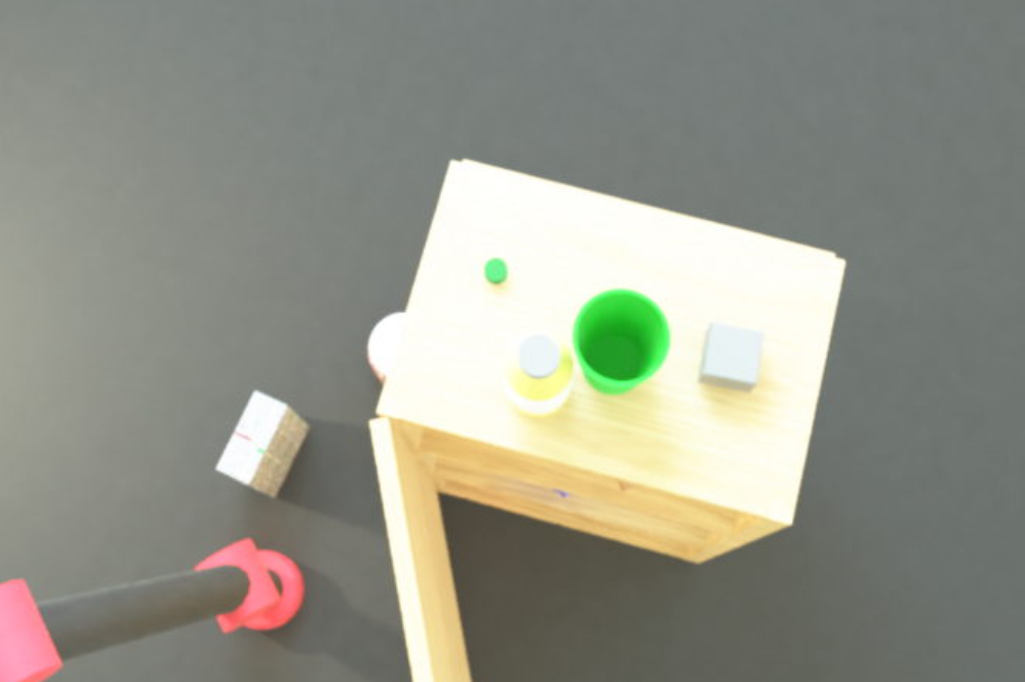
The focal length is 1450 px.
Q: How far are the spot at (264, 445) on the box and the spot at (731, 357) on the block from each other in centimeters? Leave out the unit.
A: 66.1
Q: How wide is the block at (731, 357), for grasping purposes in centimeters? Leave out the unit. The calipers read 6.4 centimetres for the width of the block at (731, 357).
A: 6.4
